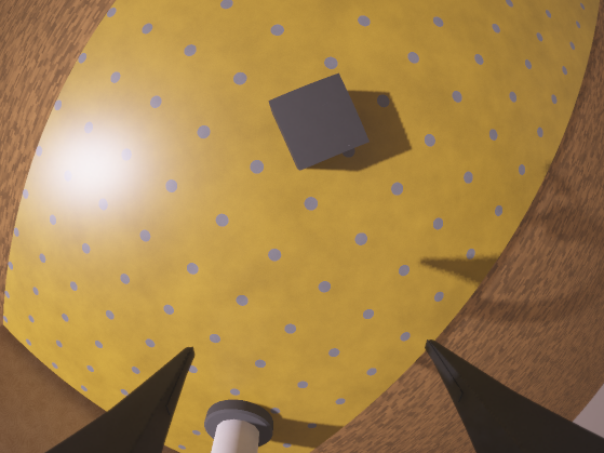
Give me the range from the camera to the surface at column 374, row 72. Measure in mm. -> 241
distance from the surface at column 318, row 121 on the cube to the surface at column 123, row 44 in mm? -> 220
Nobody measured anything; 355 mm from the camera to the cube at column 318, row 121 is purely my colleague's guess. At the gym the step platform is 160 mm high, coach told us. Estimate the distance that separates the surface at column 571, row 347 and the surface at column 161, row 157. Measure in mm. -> 2950
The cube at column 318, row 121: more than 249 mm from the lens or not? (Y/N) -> N
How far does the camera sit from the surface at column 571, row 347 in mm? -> 1583
